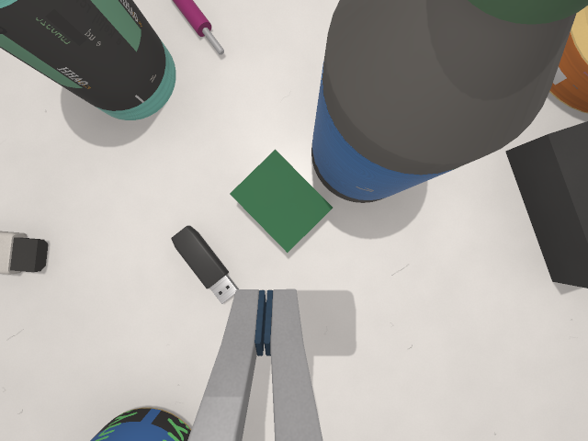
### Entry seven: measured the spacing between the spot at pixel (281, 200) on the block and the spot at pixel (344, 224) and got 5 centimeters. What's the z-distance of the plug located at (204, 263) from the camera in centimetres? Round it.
20 centimeters.

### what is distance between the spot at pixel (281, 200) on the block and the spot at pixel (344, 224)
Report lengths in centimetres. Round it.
5 centimeters.

